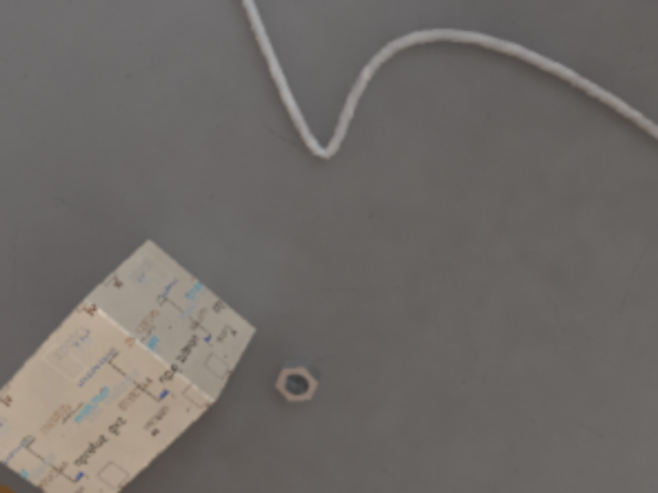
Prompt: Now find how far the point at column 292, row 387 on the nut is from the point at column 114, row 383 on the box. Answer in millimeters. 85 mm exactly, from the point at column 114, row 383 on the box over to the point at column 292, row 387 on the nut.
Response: 85 mm

